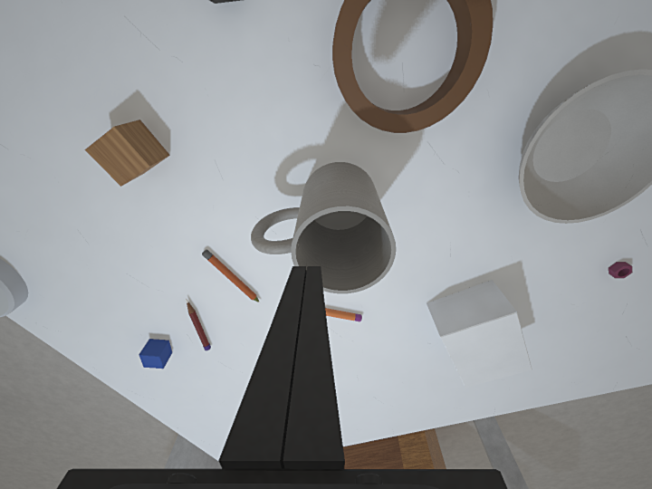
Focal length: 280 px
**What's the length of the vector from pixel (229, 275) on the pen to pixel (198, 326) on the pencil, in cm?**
9.4 centimeters

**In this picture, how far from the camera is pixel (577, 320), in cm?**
34.2 centimeters

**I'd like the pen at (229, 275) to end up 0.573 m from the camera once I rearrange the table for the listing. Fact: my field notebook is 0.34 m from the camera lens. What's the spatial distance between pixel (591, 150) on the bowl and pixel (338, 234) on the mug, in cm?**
22.1 centimeters

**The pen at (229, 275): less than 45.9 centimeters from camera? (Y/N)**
Y

